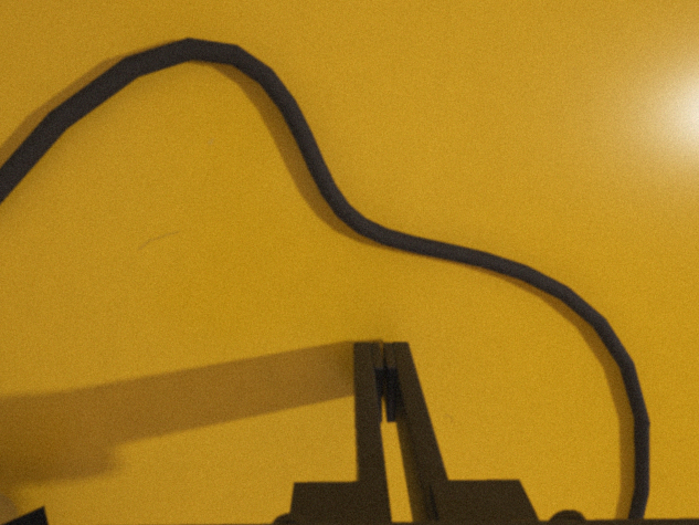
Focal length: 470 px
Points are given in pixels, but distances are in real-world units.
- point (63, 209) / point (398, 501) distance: 13.2 centimetres
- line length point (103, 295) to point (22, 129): 4.2 centimetres
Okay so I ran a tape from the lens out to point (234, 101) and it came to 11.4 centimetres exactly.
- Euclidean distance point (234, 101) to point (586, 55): 9.4 centimetres
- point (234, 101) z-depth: 11.4 centimetres
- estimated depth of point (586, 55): 12.7 centimetres
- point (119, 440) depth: 13.2 centimetres
